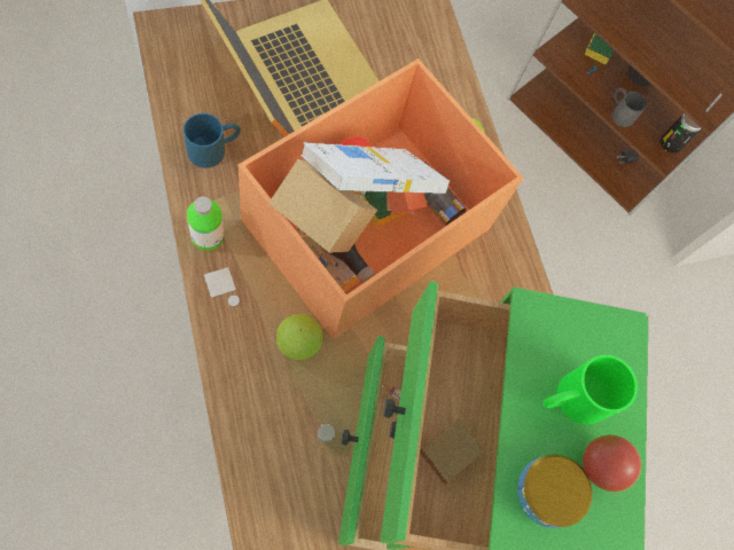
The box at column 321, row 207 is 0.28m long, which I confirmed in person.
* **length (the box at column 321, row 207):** 0.28m
